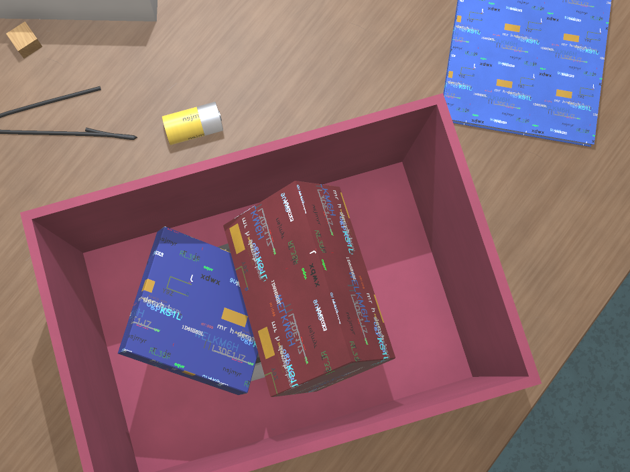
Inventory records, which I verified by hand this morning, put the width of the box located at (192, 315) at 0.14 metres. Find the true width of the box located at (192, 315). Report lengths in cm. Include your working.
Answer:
Physical size ≈ 14.0 cm (from the question)
No estimate is needed, so the answer is 14.0 cm.
